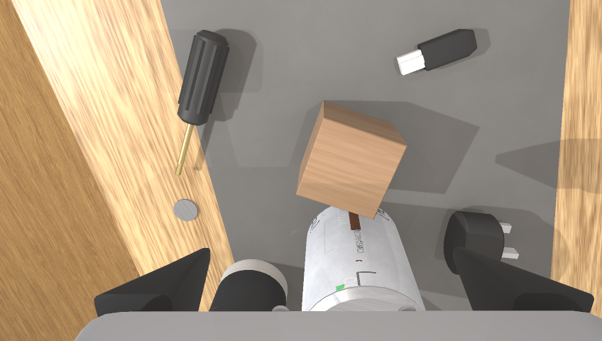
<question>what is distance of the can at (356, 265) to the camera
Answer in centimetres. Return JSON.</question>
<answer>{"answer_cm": 21.9}</answer>
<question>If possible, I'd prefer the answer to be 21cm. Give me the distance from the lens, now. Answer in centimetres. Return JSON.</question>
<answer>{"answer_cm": 21.9}</answer>
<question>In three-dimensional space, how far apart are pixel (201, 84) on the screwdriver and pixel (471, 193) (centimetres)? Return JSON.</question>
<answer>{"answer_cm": 21.4}</answer>
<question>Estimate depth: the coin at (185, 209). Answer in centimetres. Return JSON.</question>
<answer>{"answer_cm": 30.9}</answer>
